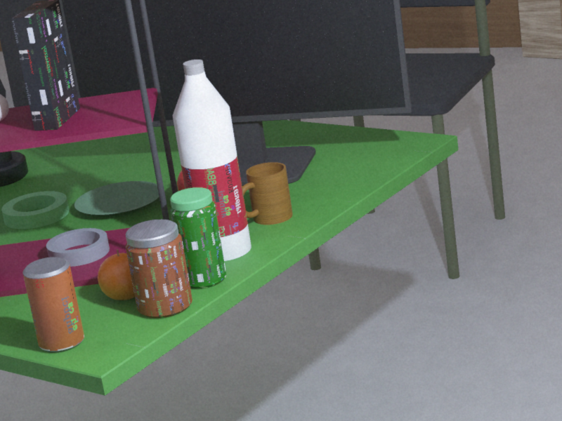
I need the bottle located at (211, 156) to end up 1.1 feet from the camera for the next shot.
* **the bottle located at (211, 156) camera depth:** 7.6 feet
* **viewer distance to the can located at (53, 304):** 7 feet
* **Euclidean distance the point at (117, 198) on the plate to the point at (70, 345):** 1.9 feet
